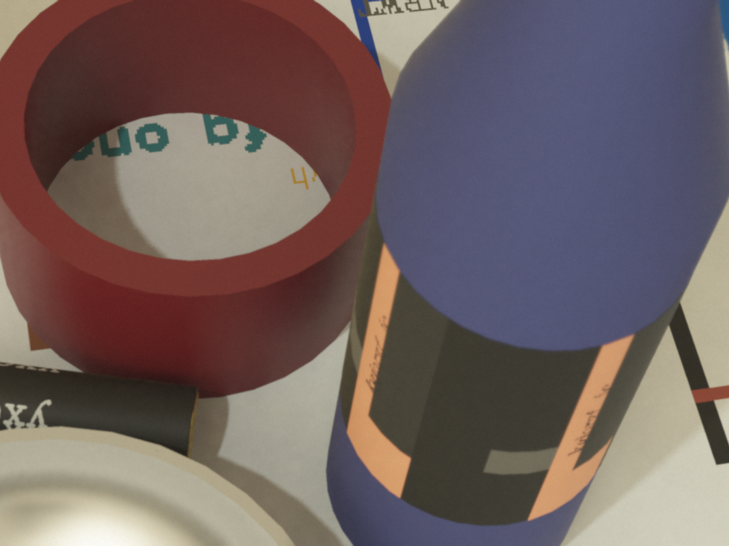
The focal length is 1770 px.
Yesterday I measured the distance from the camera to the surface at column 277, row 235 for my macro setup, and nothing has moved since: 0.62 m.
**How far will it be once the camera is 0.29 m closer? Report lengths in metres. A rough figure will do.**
0.33 m

